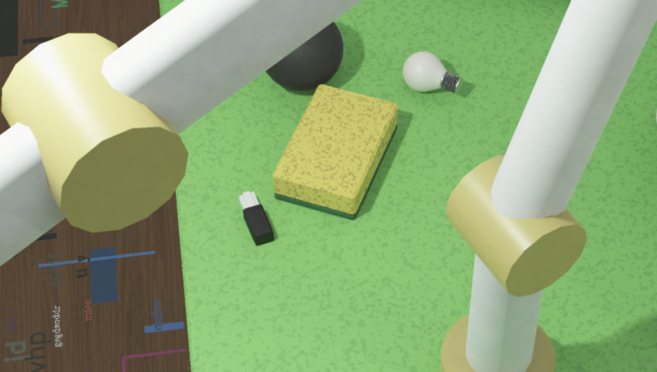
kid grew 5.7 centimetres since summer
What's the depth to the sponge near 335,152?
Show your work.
True span ≈ 6.9 cm
Opposite edges: (294, 132), (377, 170)
Span in pixels = √((377 - 294)² + (170 - 132)²) = 91 px
Focal length ≈ 1440 px
Distance from the camera = focal length · true span / span in pixels = 1440 · 6.9 / 91 = 109.2 cm
